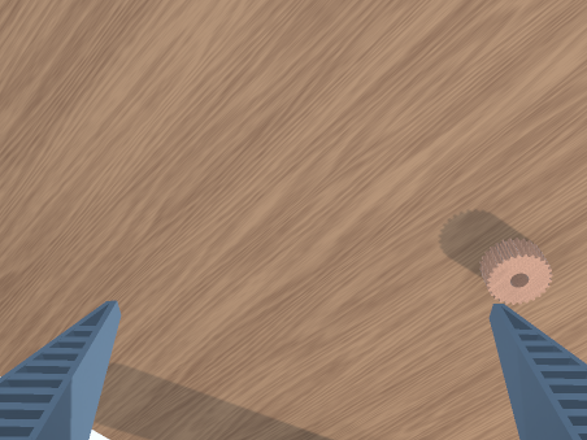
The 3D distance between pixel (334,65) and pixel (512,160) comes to 12.6 cm.
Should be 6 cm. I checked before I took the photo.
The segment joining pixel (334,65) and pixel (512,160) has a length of 6 cm.
